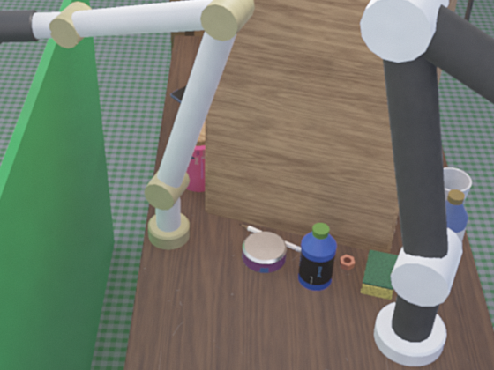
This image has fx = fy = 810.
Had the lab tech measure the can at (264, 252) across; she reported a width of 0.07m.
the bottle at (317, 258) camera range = 1.25m
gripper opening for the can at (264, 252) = 0.07m
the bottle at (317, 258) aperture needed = 0.05m
